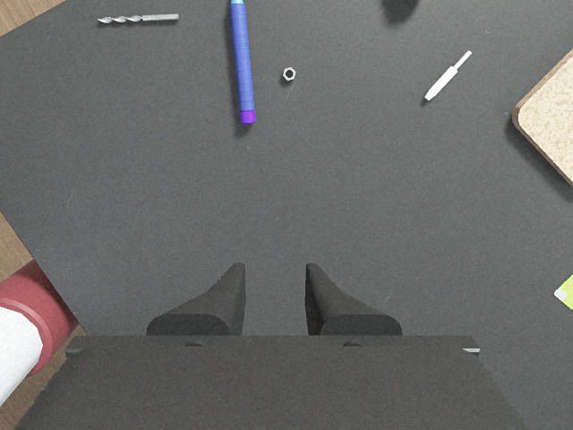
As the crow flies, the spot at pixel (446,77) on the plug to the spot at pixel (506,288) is 216 millimeters.
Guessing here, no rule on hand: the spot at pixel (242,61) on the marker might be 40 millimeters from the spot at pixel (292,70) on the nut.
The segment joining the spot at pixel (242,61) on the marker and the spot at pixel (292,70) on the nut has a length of 42 millimeters.
